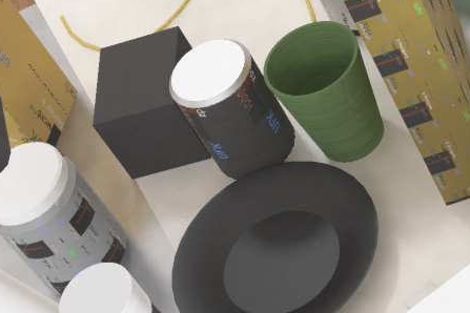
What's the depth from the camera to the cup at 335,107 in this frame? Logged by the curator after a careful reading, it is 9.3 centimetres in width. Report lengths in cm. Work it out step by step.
True span ≈ 9.3 cm (from the question)
Edges: (285, 106), (369, 80)
Apparent span = sqrt((369 - 285)^2 + (106 - 80)^2) = 88 px
Focal length ≈ 1460 px
Distance from the camera = focal length * true span / apparent span = 1460 * 9.3 / 88 = 154.3 cm
